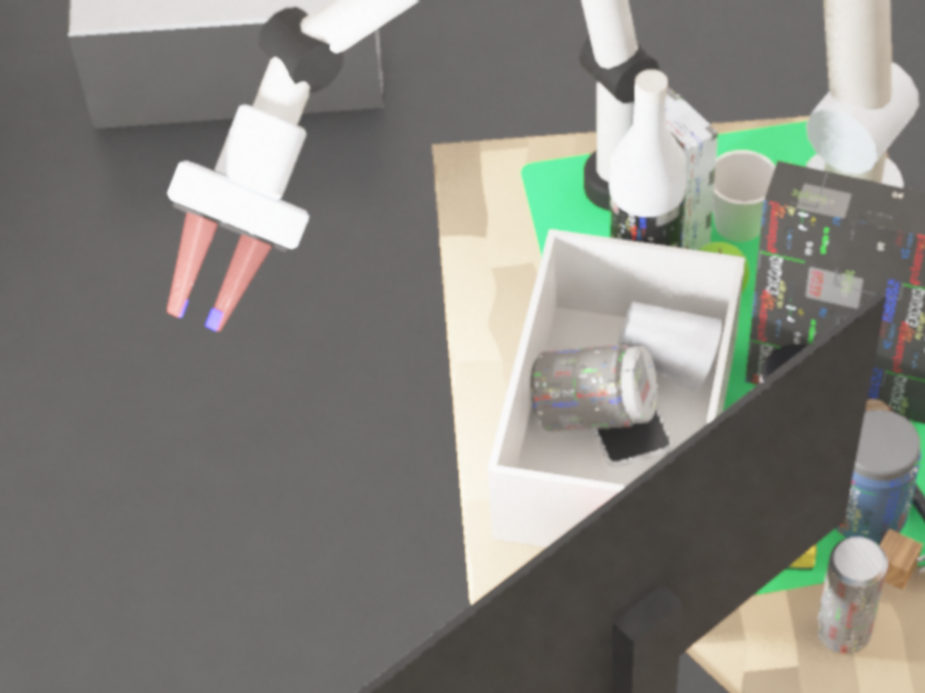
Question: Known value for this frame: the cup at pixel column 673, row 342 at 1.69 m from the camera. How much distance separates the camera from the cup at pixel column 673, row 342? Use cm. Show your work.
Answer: Distance = 169.0 cm (your figure)
There's nothing to calculate: the depth is 169.0 cm.
